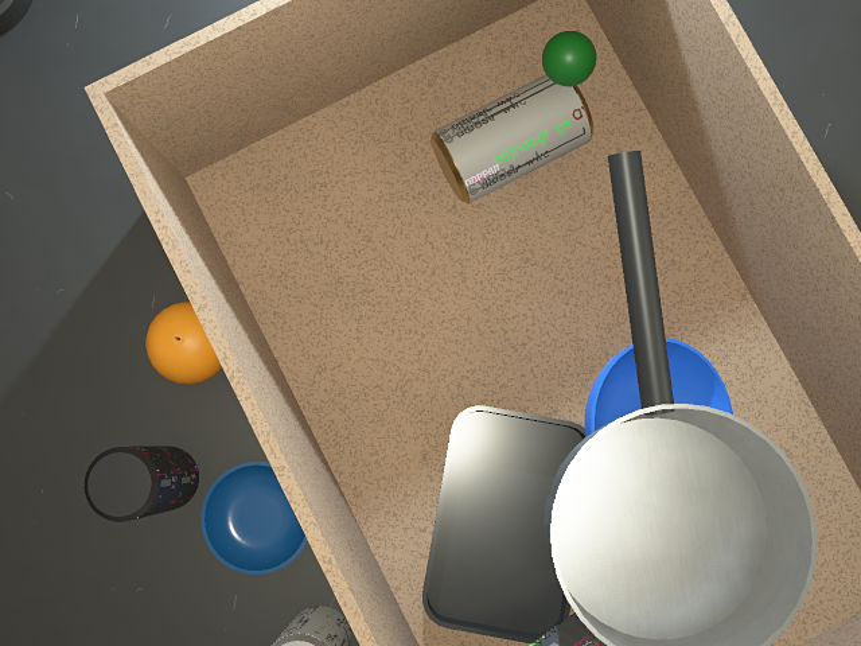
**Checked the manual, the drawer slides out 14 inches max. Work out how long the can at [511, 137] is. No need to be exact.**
5 inches

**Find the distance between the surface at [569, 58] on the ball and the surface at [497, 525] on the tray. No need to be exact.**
15 inches

